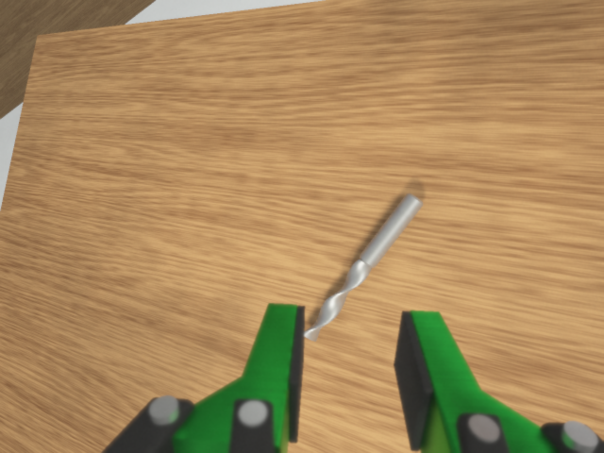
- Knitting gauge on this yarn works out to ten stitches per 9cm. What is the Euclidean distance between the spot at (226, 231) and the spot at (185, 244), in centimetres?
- 3.3cm
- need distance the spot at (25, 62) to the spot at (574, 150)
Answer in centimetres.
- 243.6cm
